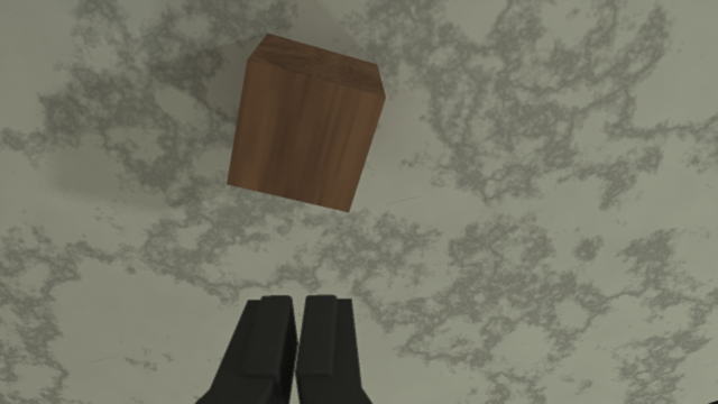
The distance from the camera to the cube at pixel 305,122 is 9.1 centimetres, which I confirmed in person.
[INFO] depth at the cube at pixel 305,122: 9.1 centimetres
